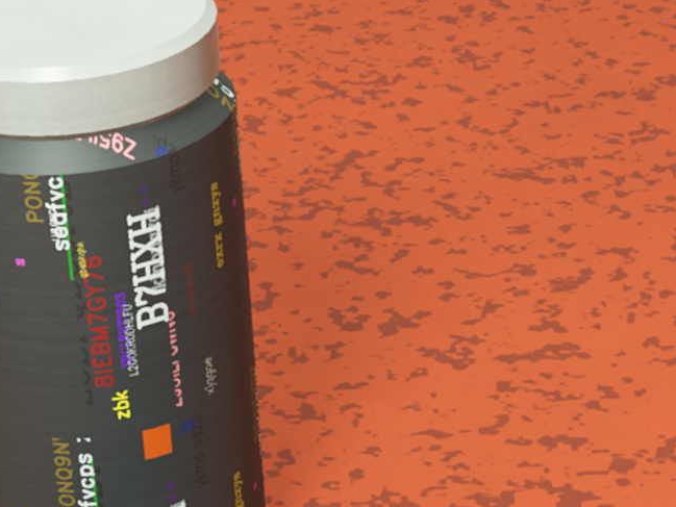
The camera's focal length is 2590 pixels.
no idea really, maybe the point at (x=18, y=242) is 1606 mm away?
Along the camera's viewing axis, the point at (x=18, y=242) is 497 mm out.
